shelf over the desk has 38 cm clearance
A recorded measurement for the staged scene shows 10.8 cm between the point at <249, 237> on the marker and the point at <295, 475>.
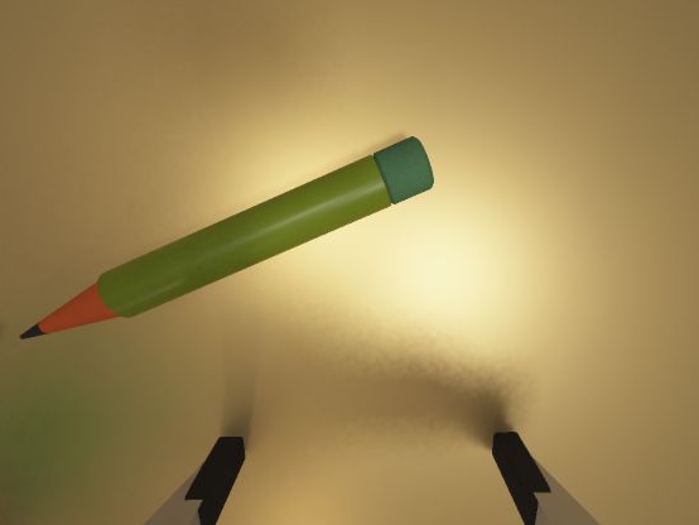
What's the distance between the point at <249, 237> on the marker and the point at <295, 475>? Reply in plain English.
It's 10.8 cm, as stated.
